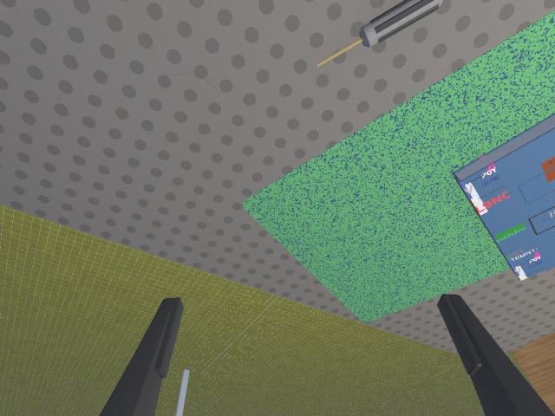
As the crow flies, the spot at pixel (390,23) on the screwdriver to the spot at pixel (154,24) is 0.183 m.
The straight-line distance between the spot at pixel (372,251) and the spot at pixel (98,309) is 1.985 m.
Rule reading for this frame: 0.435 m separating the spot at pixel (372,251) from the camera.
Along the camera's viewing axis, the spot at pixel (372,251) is 0.435 m out.
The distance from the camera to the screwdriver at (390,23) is 0.243 m.
